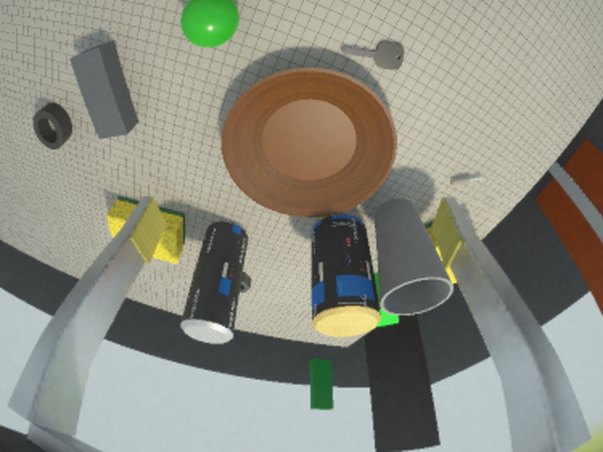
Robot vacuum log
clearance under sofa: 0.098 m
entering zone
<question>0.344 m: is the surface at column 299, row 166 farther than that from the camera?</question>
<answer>No.</answer>
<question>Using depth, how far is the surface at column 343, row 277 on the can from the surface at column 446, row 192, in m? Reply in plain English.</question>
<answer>The straight-line distance between the surface at column 343, row 277 on the can and the surface at column 446, row 192 is 0.154 m.</answer>
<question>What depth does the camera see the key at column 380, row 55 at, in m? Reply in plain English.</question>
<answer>The key at column 380, row 55 sits 0.2 m from the camera.</answer>
